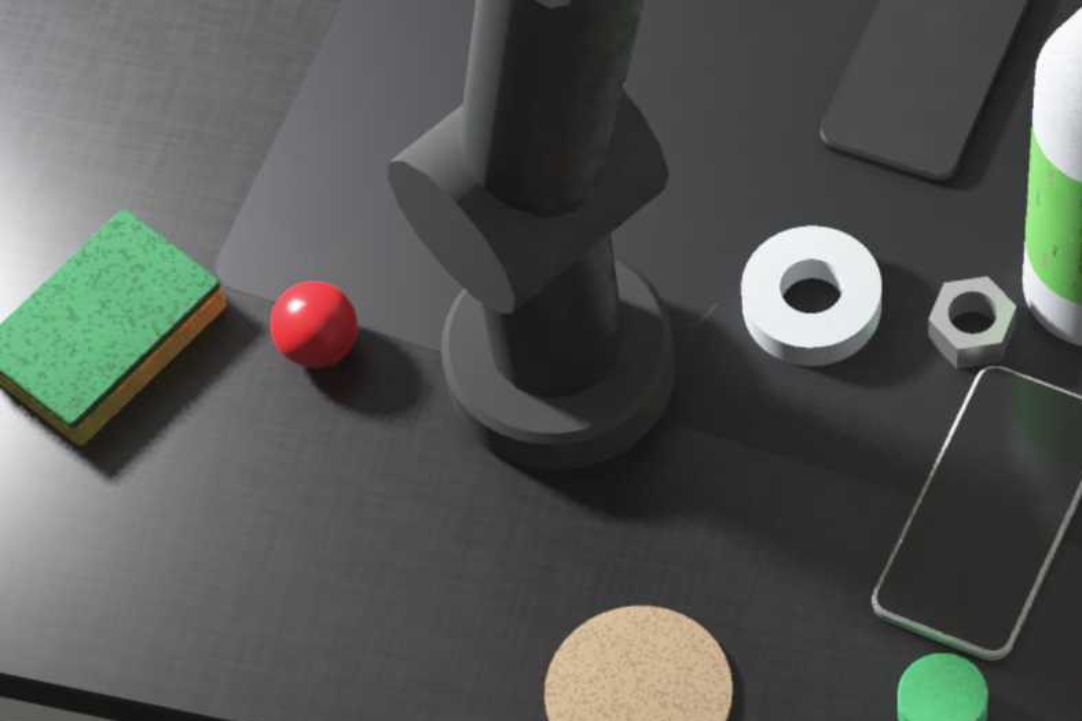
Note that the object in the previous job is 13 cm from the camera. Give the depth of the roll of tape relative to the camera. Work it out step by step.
Actual size ≈ 6.9 cm
Endpoints: (743, 296), (880, 296)
Size in the image = 880 − 743 = 137 px
Focal length ≈ 3620 px
Distance = focal length × actual size / size in the image = 3620 × 6.9 / 137 = 182.3 cm
